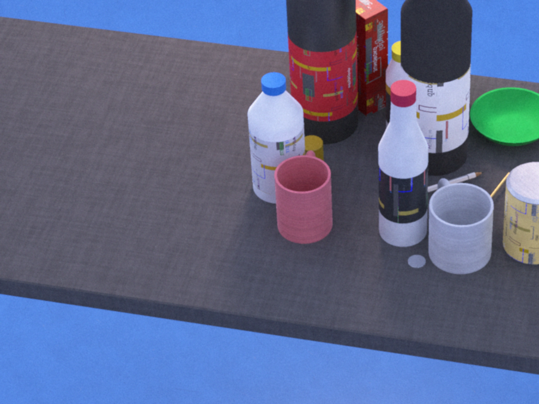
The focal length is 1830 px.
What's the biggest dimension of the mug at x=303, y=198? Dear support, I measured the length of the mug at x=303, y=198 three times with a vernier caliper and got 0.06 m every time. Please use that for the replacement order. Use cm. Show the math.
Physical size ≈ 6.0 cm (from the question)
No estimate is needed, so the answer is 6.0 cm.
